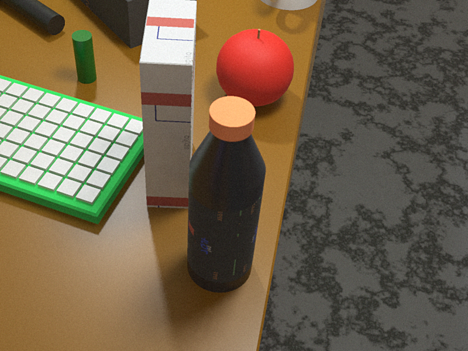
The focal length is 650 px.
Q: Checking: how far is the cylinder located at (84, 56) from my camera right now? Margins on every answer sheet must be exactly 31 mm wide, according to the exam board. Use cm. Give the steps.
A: Physical span ≈ 5.9 cm
Edge pixels: (81, 29), (87, 83)
Span in pixels = √((87 − 81)² + (83 − 29)²) = 54 px
Depth = focal length × physical span ÷ span in pixels = 650 × 5.9 ÷ 54 = 71.0 cm
